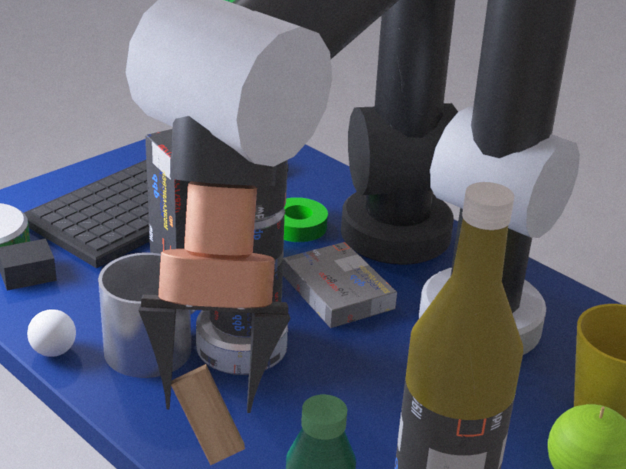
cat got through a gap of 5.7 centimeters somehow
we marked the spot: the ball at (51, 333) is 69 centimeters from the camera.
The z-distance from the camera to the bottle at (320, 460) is 50.9 centimeters.
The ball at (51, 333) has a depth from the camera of 69 centimeters.
